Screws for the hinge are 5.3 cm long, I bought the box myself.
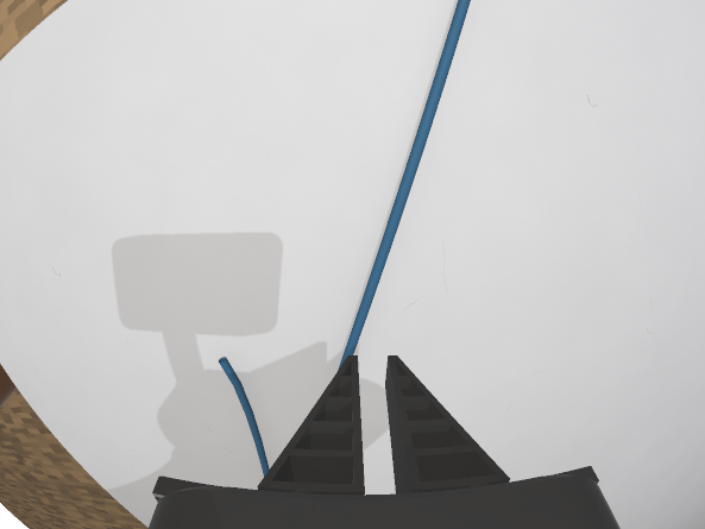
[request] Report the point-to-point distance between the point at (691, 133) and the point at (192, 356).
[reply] 25.9 cm
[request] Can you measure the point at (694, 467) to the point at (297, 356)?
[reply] 46 cm
